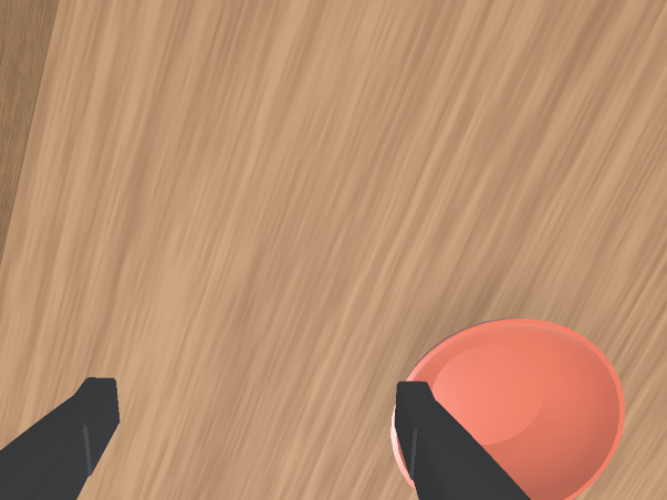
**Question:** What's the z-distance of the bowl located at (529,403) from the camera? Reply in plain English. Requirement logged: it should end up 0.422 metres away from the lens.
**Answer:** It's about 0.347 metres away.

